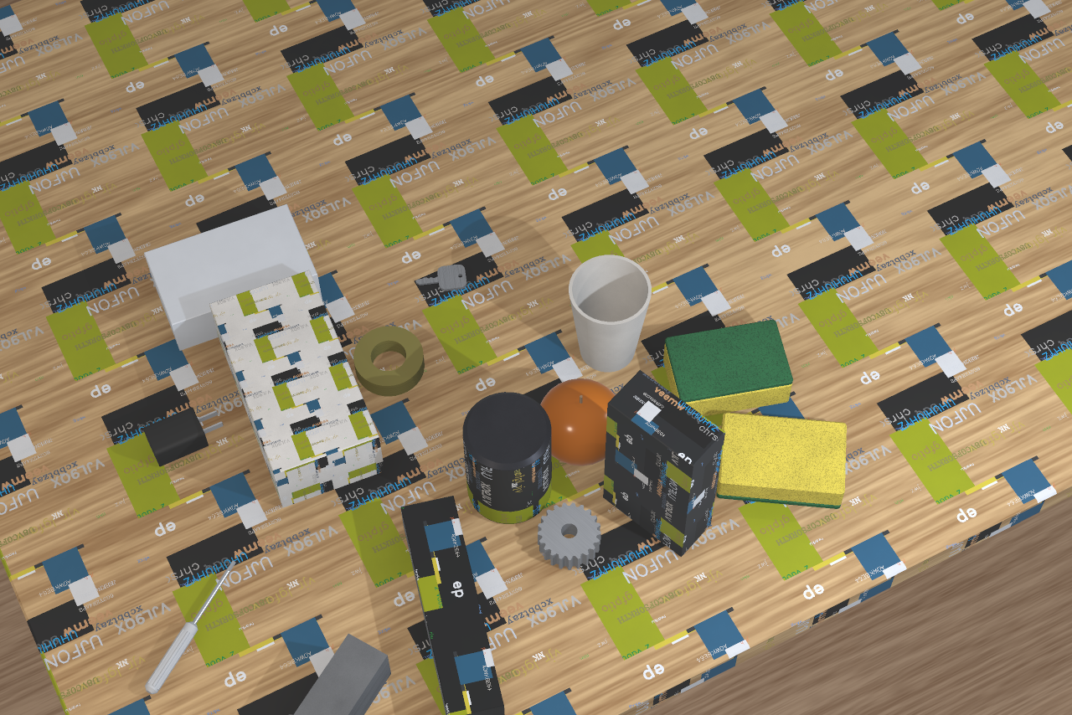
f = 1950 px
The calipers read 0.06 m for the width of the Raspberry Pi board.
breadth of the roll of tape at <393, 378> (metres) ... 0.06
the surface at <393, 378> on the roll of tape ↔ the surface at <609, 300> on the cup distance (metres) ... 0.21
